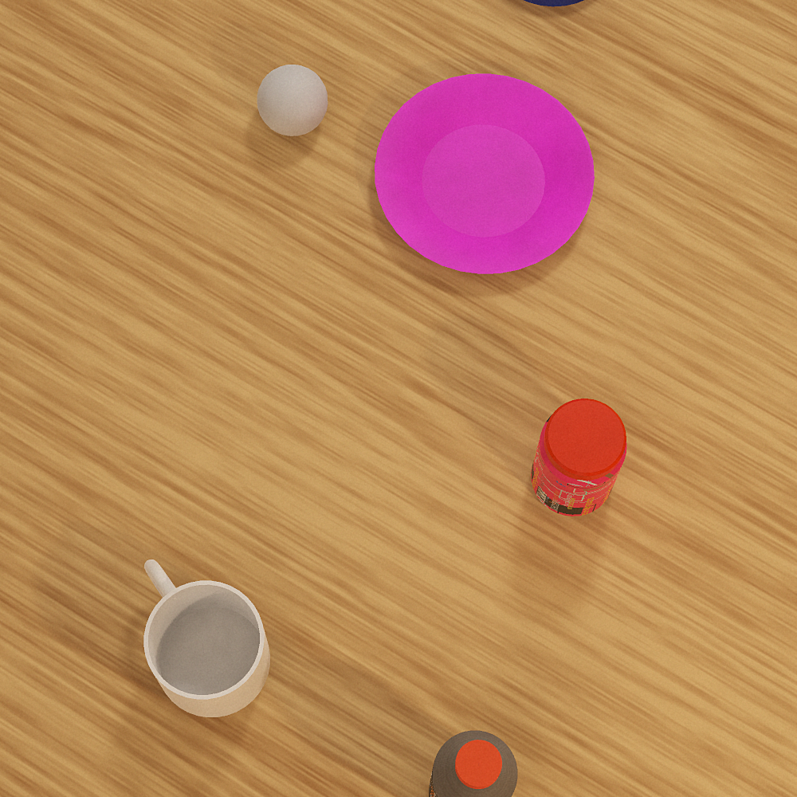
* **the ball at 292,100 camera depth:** 1.5 m.
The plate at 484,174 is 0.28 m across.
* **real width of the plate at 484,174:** 0.28 m.
